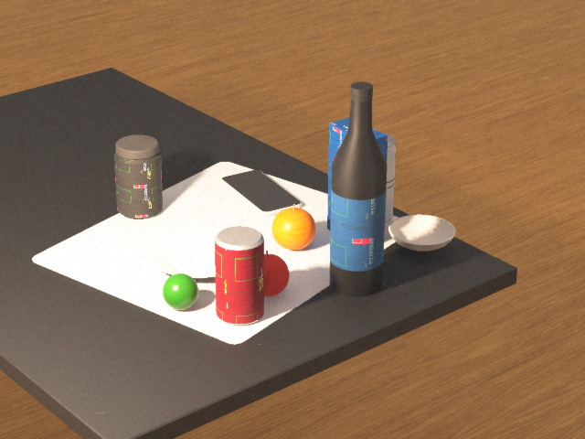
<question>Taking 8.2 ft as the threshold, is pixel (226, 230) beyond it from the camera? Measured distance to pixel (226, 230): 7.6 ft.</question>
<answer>nope</answer>
